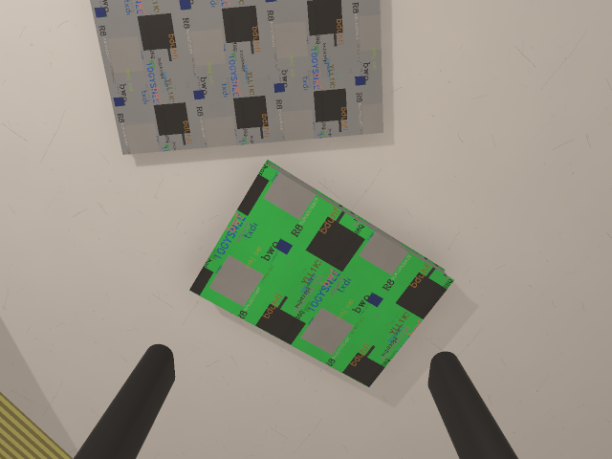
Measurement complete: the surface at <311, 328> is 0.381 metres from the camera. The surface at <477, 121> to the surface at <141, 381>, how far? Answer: 0.338 metres
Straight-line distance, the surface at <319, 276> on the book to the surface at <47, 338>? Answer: 0.294 metres
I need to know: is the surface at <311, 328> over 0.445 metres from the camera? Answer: No
